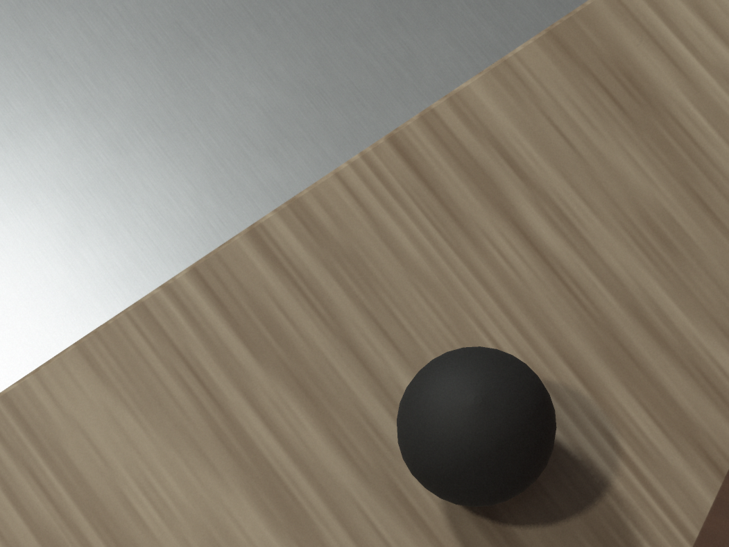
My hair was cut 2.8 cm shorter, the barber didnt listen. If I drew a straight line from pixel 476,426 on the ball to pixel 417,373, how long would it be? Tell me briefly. Straight line: 2.8 cm.
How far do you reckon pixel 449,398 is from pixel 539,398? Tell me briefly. The distance is about 2.5 cm.
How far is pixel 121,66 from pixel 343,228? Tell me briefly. Approximately 84.5 cm.
